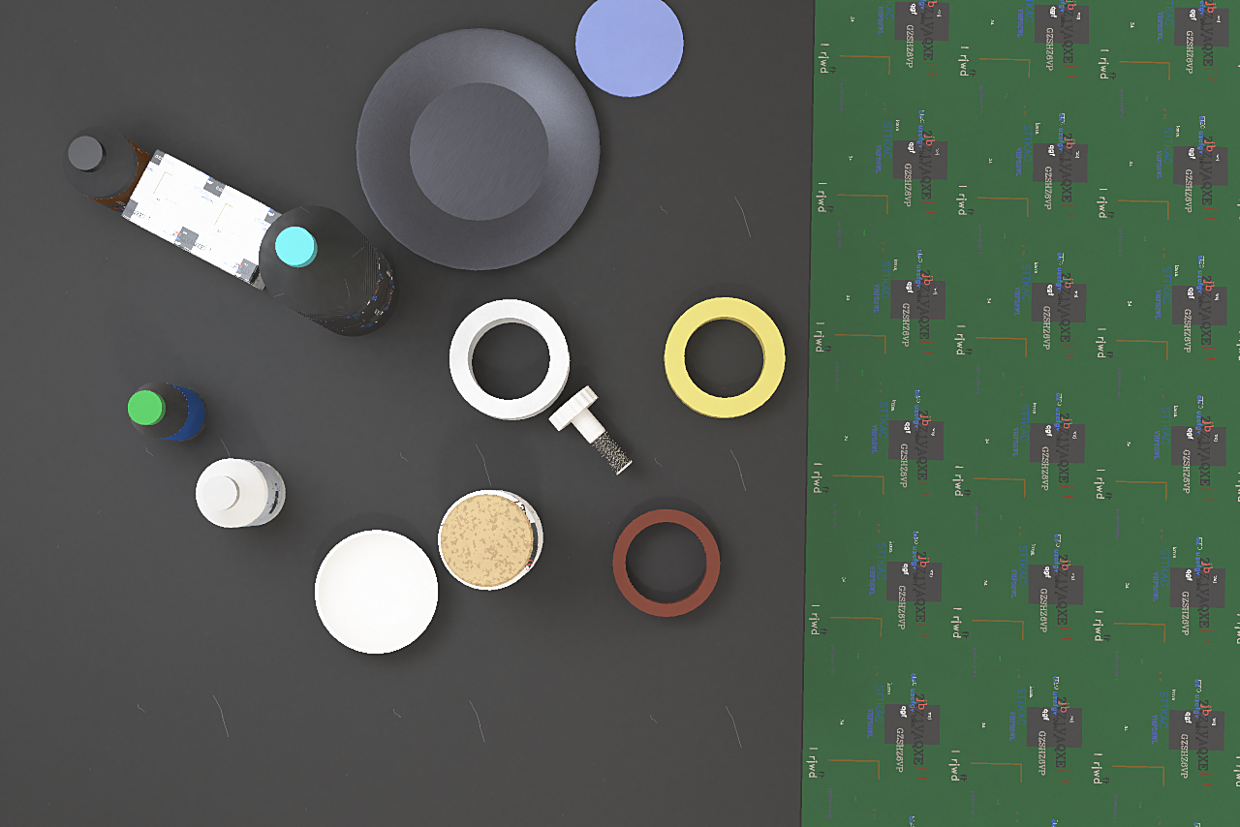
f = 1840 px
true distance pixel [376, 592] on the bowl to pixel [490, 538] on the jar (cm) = 18
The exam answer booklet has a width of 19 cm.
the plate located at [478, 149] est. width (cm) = 23
